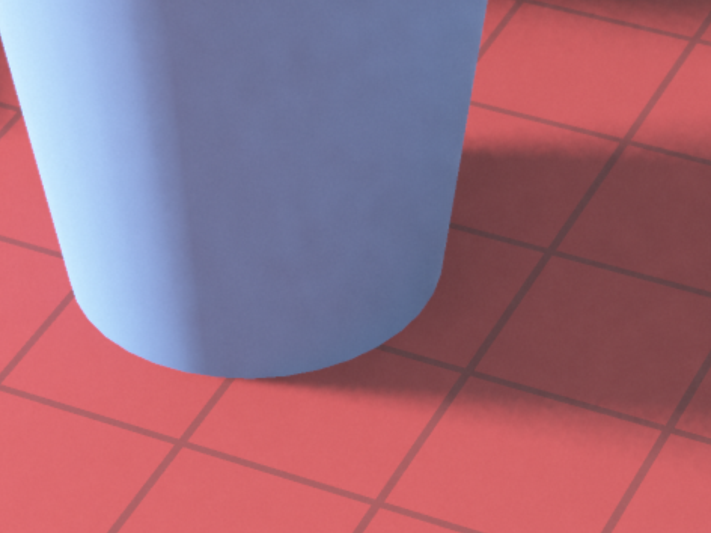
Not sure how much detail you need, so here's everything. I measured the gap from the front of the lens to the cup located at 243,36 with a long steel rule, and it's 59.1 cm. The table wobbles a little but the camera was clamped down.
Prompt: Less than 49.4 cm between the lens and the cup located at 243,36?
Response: No

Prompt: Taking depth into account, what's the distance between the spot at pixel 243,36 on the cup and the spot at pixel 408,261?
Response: 8.2 cm

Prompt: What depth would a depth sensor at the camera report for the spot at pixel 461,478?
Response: 63.4 cm

